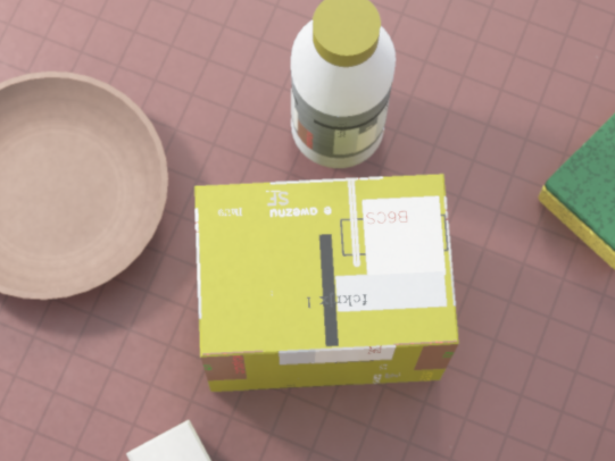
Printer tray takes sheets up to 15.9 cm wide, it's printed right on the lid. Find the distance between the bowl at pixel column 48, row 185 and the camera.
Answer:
The bowl at pixel column 48, row 185 has a depth from the camera of 72.5 cm.
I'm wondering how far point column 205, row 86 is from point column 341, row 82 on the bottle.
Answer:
Between point column 341, row 82 on the bottle and point column 205, row 86, the distance is 12.5 cm.
